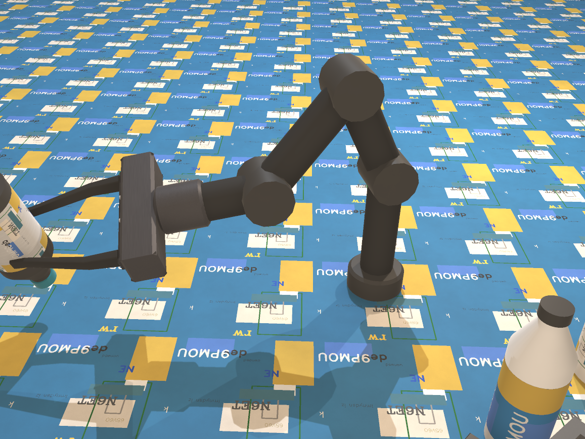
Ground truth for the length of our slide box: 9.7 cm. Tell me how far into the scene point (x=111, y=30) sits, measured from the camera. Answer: About 196.3 cm.
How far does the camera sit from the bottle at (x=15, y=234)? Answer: About 66.4 cm.
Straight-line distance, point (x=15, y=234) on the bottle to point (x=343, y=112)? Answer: About 38.5 cm.
